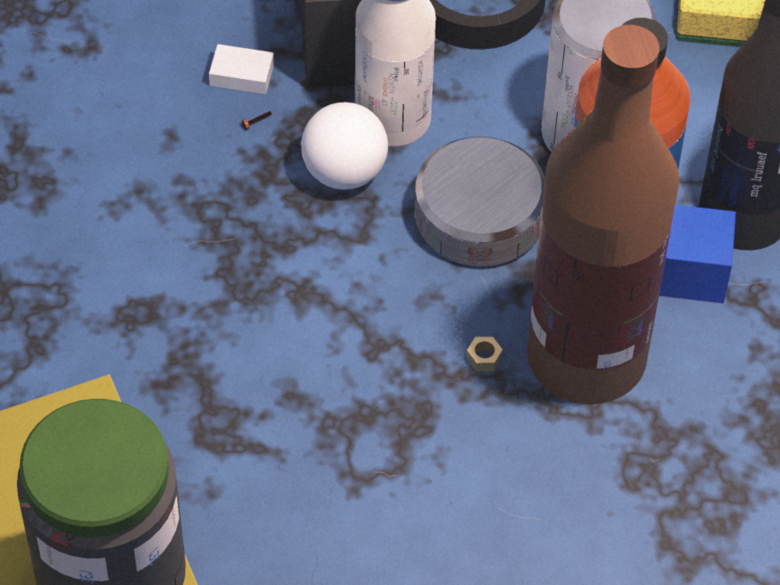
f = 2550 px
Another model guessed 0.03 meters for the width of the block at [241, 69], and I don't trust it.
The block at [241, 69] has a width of 0.04 meters.
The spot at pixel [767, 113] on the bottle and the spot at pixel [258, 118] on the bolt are 0.36 meters apart.
